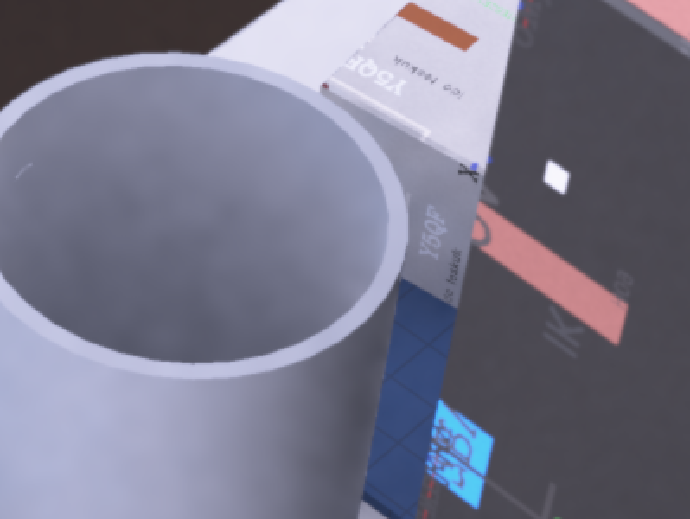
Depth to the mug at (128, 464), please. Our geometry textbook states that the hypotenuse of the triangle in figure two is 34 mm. 465 mm
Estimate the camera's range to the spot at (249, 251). 523 mm
